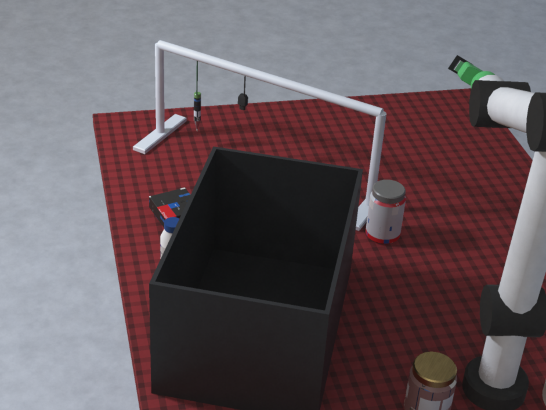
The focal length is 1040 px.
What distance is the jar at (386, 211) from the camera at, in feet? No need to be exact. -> 6
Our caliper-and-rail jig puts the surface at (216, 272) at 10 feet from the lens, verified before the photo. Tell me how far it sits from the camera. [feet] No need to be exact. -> 10
